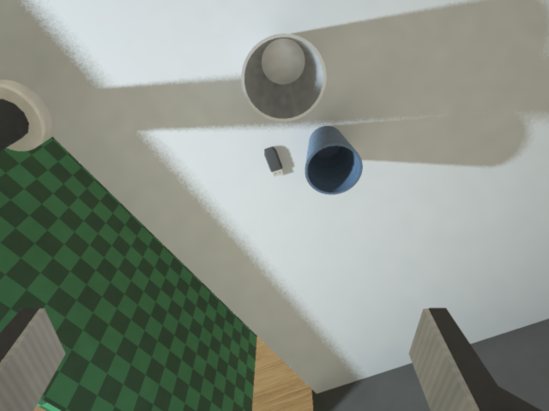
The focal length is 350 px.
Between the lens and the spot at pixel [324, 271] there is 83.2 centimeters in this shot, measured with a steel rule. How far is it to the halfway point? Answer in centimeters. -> 41.6
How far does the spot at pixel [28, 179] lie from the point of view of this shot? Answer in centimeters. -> 88.7
